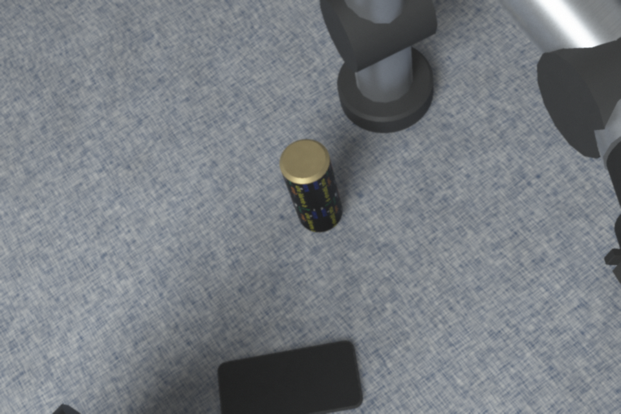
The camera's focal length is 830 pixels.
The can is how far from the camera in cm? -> 85
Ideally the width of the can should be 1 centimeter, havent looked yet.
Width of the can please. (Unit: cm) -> 5
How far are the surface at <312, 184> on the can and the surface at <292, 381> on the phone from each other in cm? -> 21
